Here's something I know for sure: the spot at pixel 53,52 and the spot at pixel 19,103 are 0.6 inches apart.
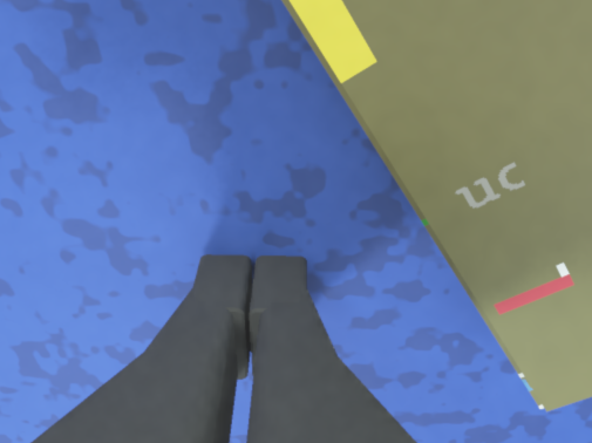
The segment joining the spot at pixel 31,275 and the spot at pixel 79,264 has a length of 0.6 inches.
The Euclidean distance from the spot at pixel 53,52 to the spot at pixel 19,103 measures 0.6 inches.
